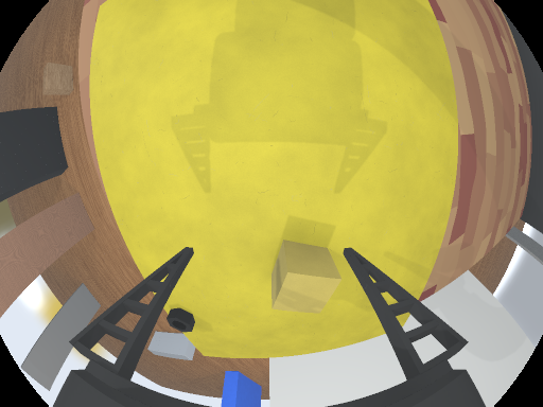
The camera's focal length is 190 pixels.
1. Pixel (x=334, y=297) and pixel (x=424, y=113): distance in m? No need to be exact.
0.21
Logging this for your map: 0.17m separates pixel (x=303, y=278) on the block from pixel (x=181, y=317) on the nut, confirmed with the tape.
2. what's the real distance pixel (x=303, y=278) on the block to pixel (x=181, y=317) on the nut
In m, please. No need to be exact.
0.17
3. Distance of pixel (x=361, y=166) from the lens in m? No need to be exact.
0.13
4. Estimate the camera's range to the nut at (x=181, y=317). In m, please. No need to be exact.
0.18
